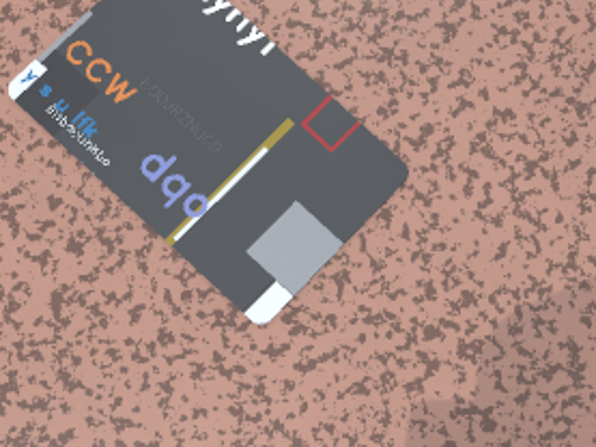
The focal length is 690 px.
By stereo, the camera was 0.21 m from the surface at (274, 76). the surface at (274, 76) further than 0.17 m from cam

yes

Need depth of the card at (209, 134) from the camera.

0.21 m

